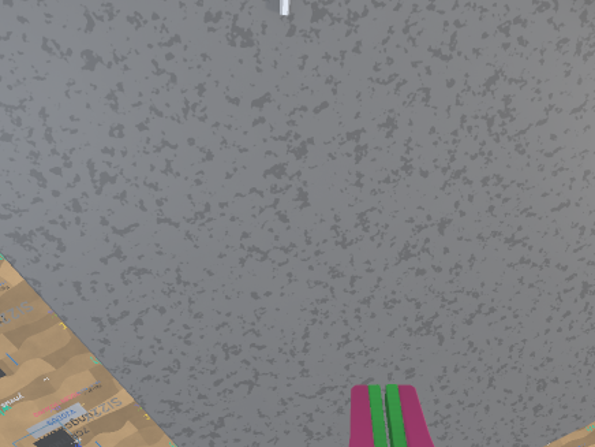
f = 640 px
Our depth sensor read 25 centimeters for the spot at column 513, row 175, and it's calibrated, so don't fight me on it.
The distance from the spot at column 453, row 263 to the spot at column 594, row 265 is 7 centimeters.
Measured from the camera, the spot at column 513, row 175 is 25 centimeters away.
